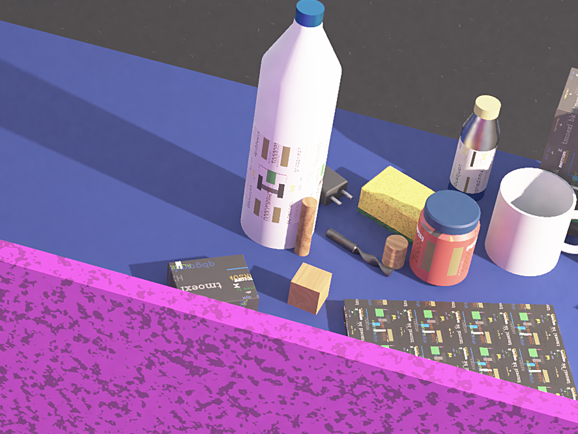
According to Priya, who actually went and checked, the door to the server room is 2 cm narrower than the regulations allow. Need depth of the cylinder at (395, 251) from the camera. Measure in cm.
182.7
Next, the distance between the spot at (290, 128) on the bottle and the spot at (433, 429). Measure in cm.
66.6
